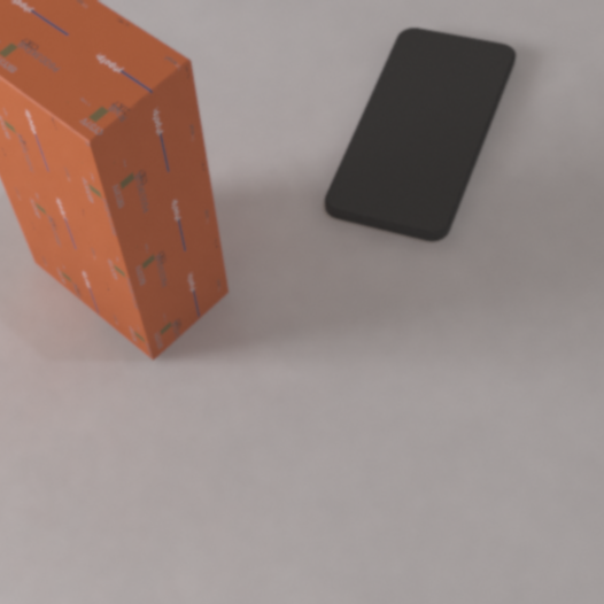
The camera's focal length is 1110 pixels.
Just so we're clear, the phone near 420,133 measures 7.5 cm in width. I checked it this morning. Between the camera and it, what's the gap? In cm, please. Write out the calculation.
Physical size = 7.5 cm (your figure)
Opposite edges: (364, 109), (479, 154)
Apparent size = sqrt((479 - 364)**2 + (154 - 109)**2) = 123 px
Depth = focal length * physical size / apparent size = 1110 * 7.5 / 123 = 67.7 cm
